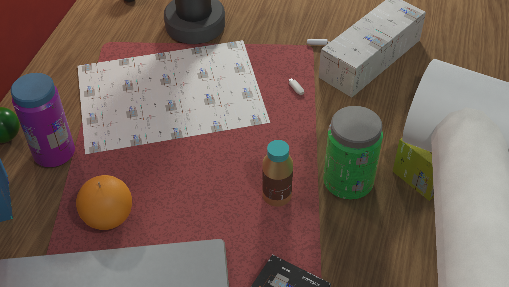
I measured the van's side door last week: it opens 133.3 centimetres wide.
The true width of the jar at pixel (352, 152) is 7.3 centimetres.
